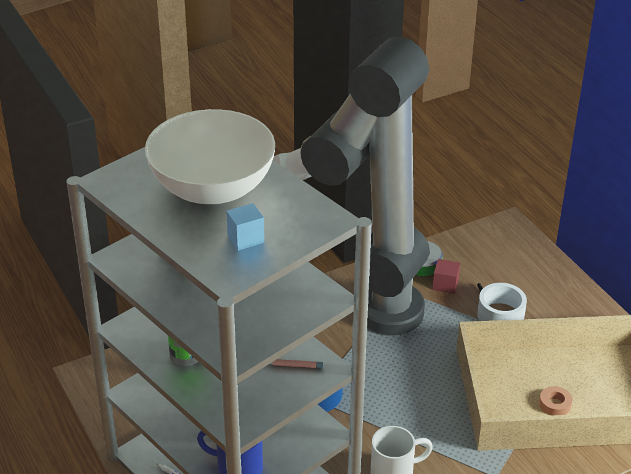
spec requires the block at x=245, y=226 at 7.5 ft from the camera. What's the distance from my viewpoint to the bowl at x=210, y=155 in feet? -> 6.4 ft
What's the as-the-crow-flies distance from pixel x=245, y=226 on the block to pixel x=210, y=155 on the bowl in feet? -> 0.7 ft
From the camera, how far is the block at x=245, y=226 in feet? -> 5.8 ft
